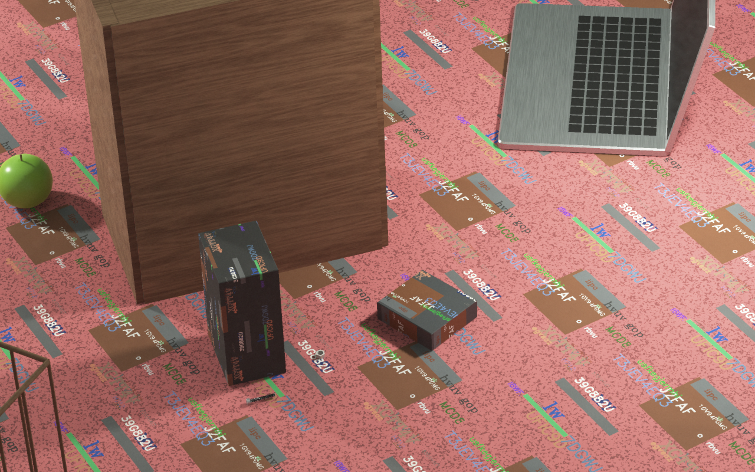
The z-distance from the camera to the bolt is 2.71 m.
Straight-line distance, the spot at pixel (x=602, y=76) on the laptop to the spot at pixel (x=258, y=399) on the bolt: 0.73 m.
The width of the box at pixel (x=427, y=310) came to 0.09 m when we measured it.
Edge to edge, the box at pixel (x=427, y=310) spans 0.09 m.
